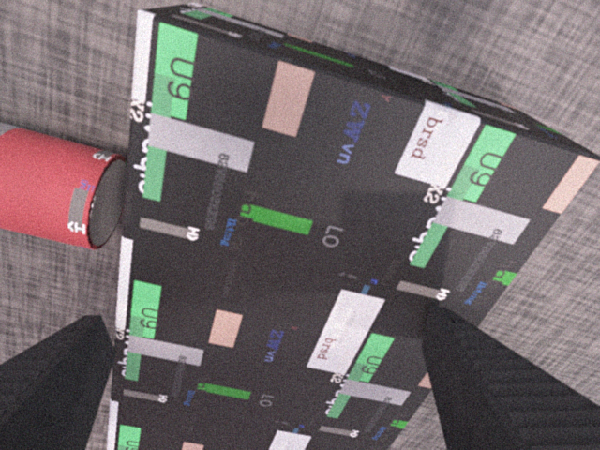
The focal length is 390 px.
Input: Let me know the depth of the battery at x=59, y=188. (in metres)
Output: 0.115 m
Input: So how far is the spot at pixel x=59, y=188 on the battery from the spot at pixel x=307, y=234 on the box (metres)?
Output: 0.074 m
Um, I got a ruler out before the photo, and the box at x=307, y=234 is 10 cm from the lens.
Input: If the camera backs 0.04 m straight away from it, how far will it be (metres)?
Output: 0.14 m
